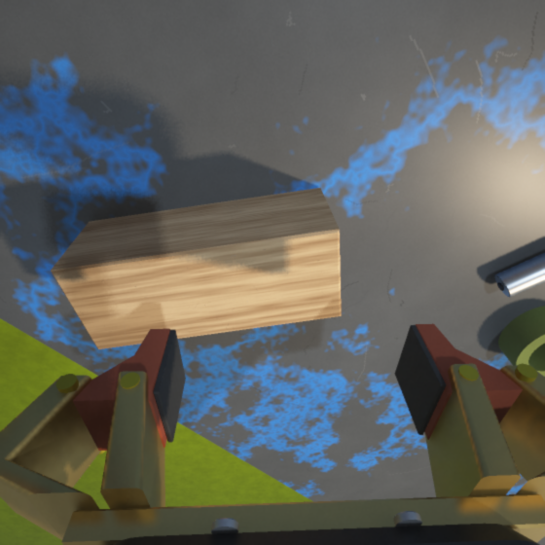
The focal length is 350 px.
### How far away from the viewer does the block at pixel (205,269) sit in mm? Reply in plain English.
About 138 mm from the camera.

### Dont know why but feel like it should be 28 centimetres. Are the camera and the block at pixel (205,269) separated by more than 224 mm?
No.

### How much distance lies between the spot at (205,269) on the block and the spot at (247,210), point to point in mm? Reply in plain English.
approx 35 mm

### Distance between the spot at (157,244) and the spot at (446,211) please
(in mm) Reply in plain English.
The distance is about 140 mm.

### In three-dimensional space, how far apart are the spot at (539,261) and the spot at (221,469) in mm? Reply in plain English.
They're about 2364 mm apart.

